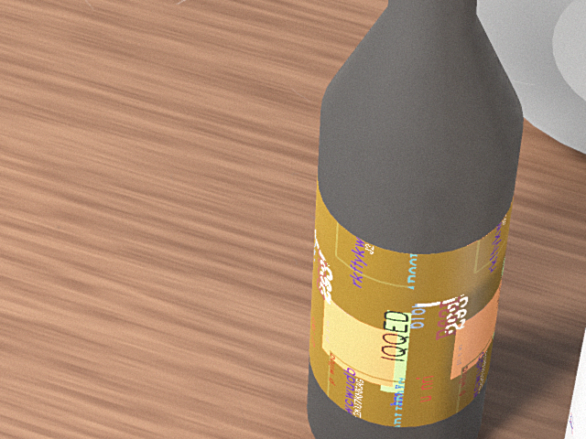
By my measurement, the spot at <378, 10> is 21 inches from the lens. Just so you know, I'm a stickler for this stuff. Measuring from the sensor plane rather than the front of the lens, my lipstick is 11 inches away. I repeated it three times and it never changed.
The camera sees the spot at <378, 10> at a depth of 21 inches.
